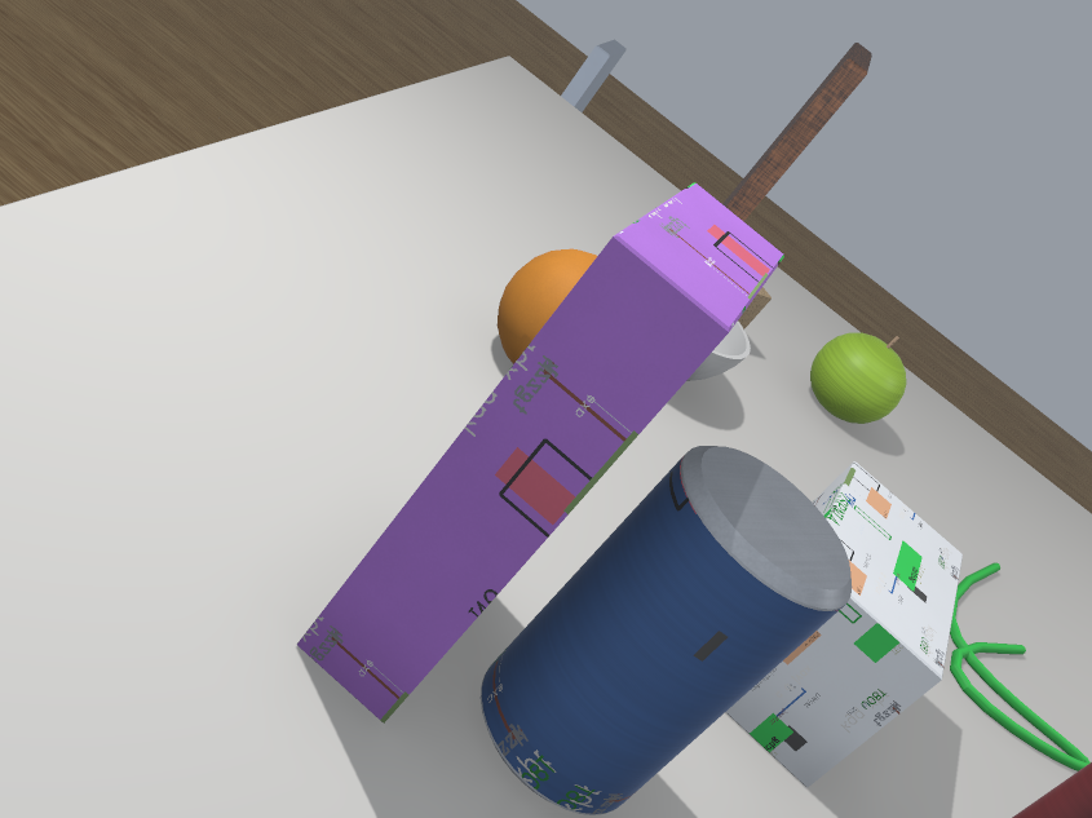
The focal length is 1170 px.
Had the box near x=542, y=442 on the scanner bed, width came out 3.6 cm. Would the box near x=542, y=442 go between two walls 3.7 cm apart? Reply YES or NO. YES
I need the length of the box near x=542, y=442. It's 18.6 cm long.
